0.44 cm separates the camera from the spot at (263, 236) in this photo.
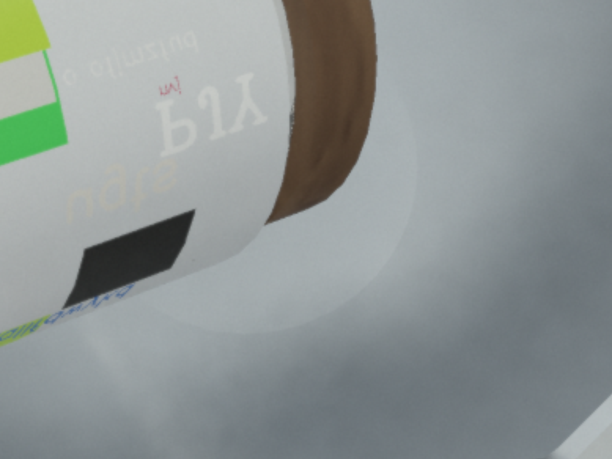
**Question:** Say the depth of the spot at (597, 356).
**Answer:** approximately 0.4 m

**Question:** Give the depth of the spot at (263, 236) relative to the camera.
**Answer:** It looks closer to 0.44 m, so I'd double-check that 0.44 cm.

